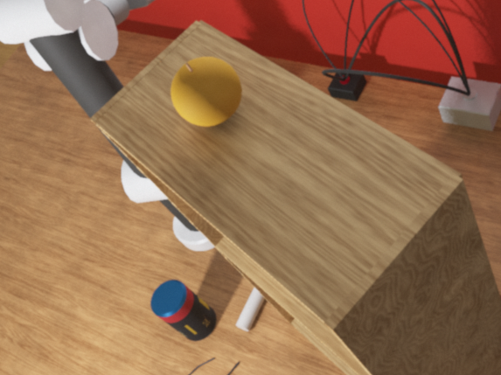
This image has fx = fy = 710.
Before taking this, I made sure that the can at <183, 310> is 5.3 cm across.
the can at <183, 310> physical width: 5.3 cm
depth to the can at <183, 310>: 99 cm
